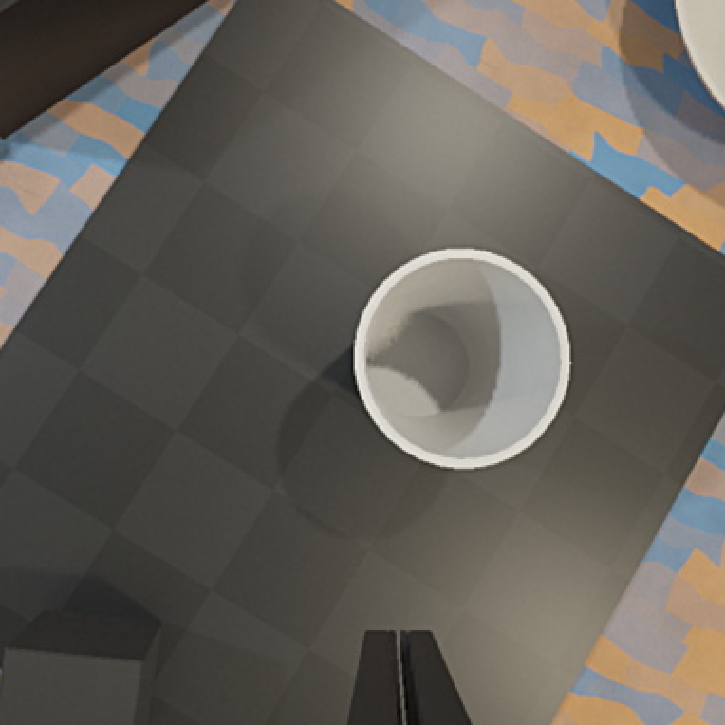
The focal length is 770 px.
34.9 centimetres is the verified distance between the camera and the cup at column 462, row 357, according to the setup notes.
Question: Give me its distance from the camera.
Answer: 34.9 centimetres.

